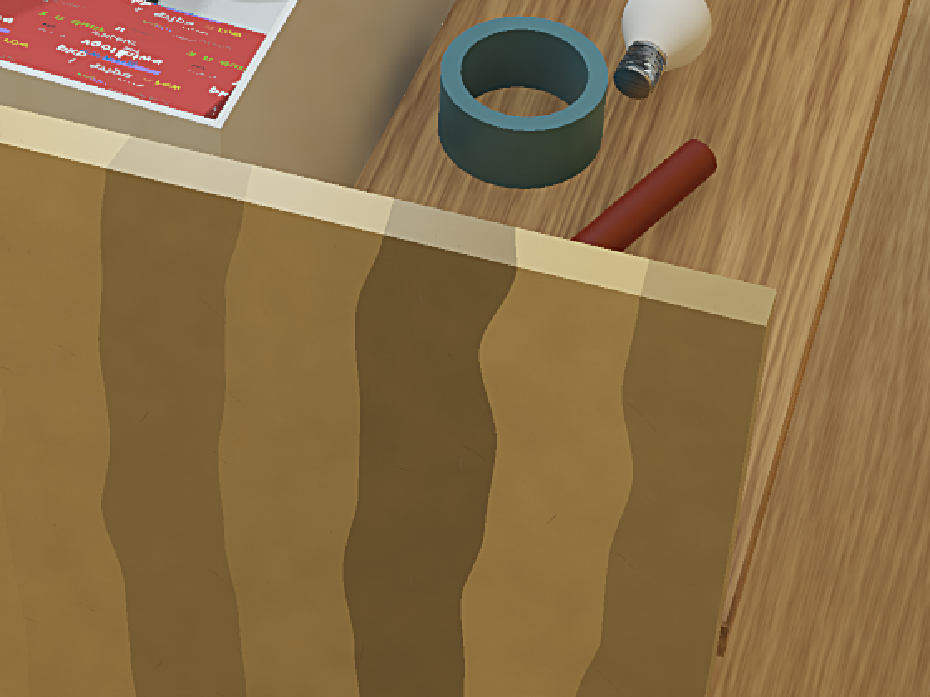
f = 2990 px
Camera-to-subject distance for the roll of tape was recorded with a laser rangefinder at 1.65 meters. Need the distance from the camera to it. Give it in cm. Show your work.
Distance from the camera = 165.0 cm, as given
Answer: 165.0 cm
